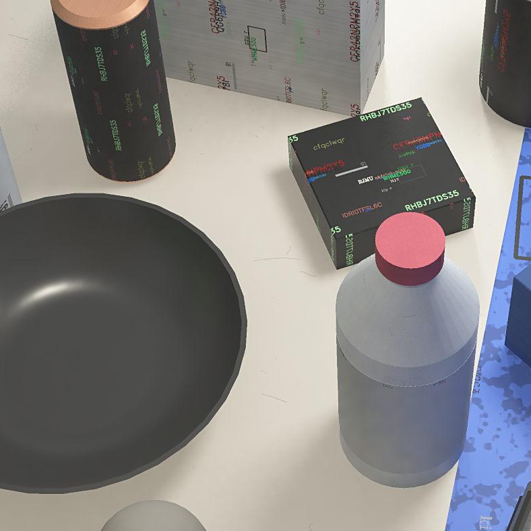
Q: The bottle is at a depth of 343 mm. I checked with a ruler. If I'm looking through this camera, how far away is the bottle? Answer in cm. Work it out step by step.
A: Distance: about 34.3 cm, as given
There's nothing to calculate: the depth is 34.3 cm.
